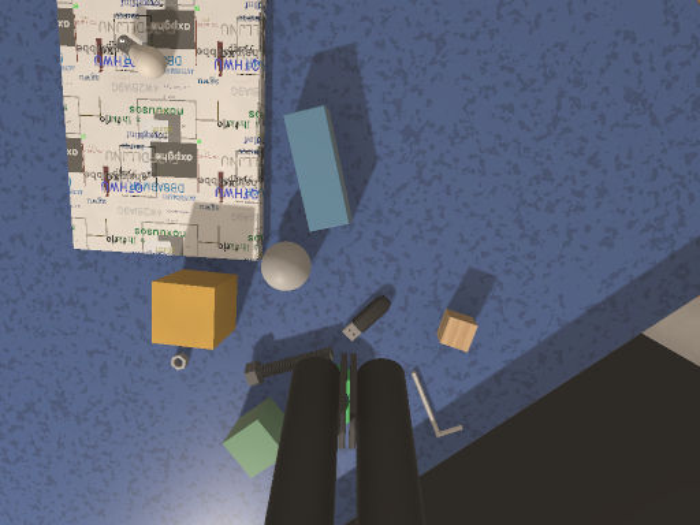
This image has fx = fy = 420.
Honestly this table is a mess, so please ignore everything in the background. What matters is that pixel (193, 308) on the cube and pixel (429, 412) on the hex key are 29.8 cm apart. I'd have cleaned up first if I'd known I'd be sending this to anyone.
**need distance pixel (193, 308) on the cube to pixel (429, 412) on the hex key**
29.8 cm.

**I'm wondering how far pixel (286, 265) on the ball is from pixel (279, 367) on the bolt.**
13.4 cm.

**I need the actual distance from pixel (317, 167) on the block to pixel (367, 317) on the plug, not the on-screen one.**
17.7 cm.

